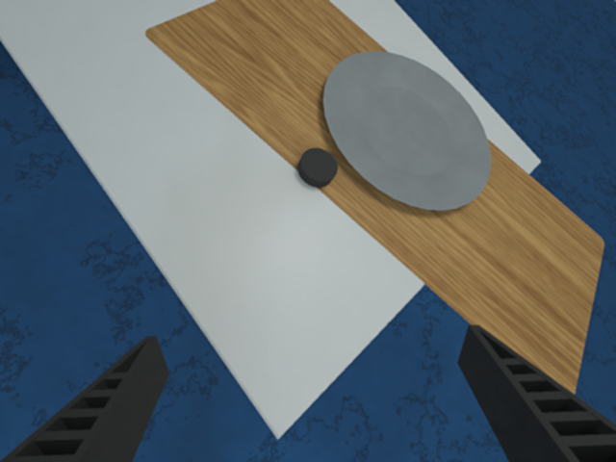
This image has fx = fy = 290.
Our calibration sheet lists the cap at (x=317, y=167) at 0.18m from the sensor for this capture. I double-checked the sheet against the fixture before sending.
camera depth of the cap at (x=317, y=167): 0.18m
